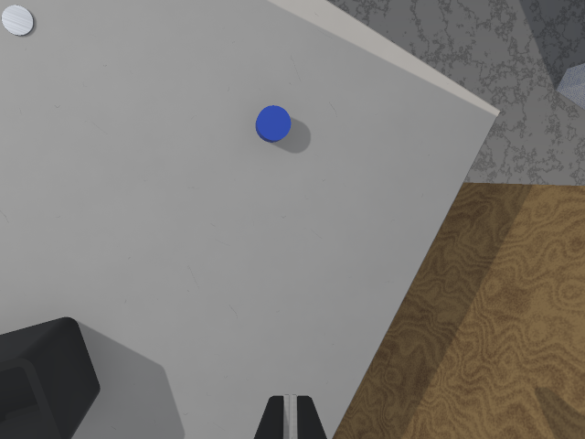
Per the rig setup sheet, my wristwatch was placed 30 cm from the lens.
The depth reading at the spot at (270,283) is 36.2 cm.
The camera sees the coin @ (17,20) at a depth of 30 cm.
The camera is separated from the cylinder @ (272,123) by 32.4 cm.
